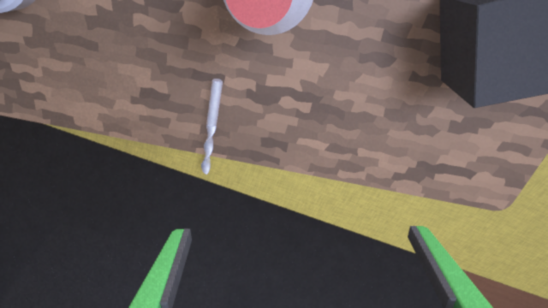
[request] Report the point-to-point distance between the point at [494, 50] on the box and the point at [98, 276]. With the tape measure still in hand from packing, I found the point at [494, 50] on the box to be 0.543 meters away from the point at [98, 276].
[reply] The answer is 0.543 meters.
